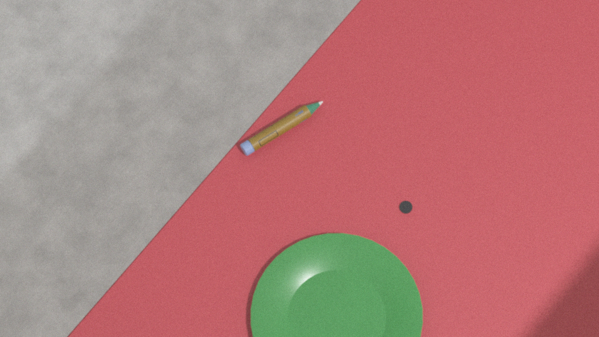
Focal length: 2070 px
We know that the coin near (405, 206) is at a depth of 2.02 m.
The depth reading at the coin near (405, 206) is 2.02 m.
